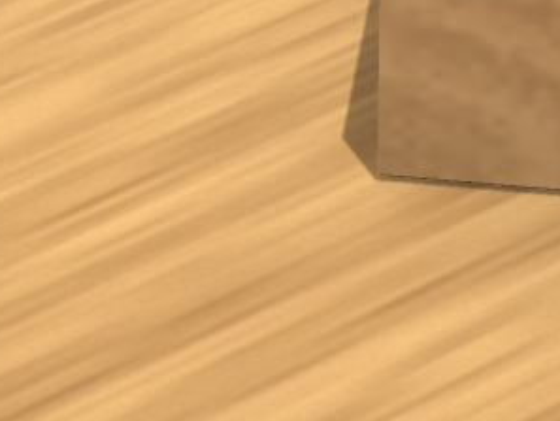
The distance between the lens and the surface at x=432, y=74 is 44 centimetres.
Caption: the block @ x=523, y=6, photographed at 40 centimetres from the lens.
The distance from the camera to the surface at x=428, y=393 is 39 centimetres.
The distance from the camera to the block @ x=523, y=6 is 40 centimetres.
